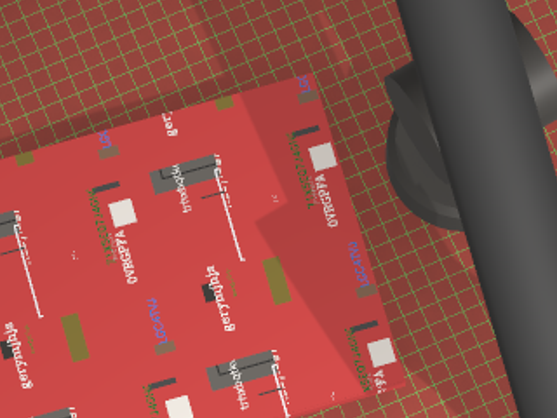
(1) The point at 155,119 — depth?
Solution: Approximately 1.79m
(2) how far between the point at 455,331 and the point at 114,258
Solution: Approximately 0.17m
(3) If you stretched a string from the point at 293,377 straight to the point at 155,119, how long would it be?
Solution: Approximately 0.15m
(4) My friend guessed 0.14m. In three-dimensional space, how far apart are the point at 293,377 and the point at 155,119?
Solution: Approximately 0.15m
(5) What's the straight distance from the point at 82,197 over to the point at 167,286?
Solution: Approximately 0.06m
